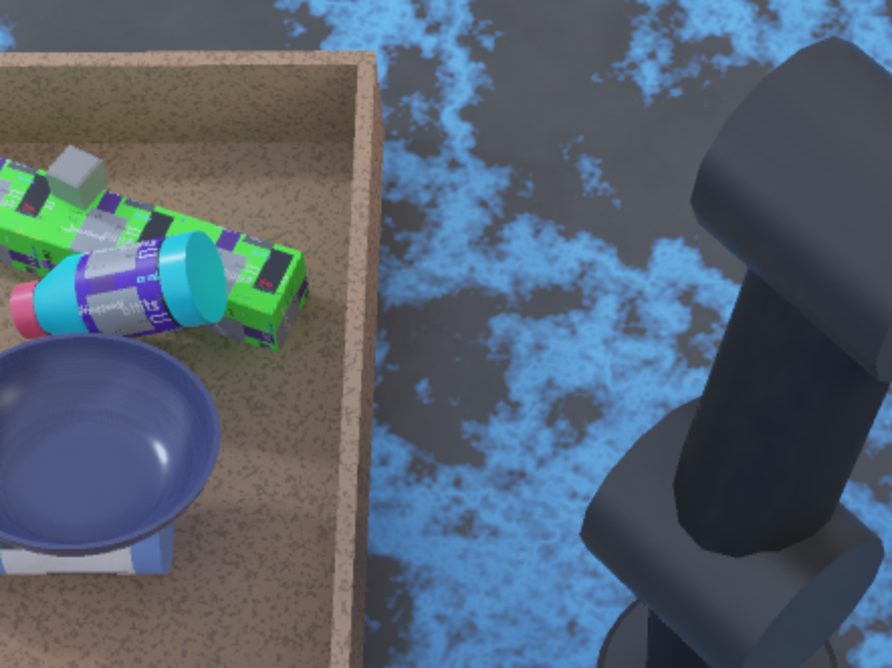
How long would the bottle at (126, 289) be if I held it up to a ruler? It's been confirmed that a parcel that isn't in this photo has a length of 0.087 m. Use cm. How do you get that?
Depth: about 144.0 cm
Edge pixels: (13, 312), (225, 273)
Size in the image = sqrt((225 - 13)^2 + (312 - 273)^2) = 216 px
Focal length: about 2750 px
Actual size = depth * size in the image / focal length = 144.0 * 216 / 2750 = 11.3 cm
